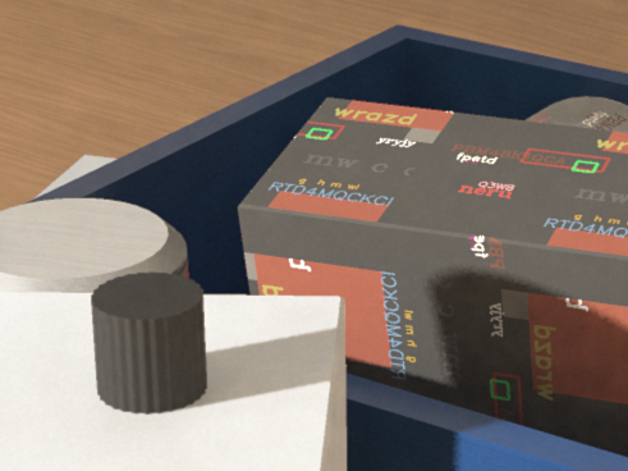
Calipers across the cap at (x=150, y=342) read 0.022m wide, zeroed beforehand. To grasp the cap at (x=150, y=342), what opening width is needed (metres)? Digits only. 0.022
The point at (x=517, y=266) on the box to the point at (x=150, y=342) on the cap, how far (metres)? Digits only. 0.247
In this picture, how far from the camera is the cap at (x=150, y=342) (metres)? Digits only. 0.419
